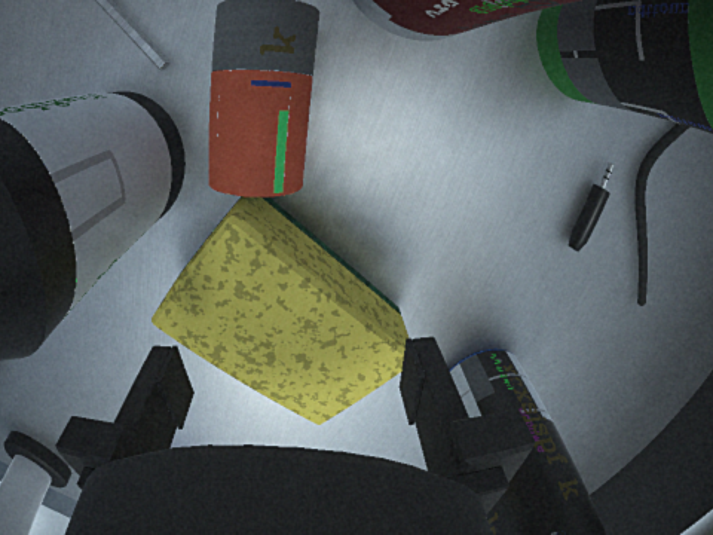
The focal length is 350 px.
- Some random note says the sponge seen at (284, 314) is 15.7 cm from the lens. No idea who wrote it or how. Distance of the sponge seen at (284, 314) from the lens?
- Relative to the camera, the sponge seen at (284, 314) sits at a depth of 11.6 cm.
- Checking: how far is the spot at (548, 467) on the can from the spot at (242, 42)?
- Taking depth into account, the spot at (548, 467) on the can and the spot at (242, 42) are 18.8 cm apart.
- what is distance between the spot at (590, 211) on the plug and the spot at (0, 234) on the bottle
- Taking depth into account, the spot at (590, 211) on the plug and the spot at (0, 234) on the bottle are 20.7 cm apart.
